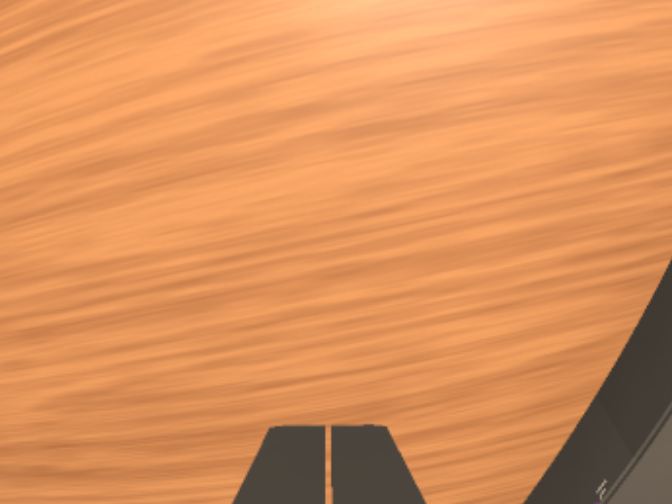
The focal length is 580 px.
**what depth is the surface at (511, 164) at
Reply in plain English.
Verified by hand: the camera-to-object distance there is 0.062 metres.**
0.062 metres, going by the figure you gave.

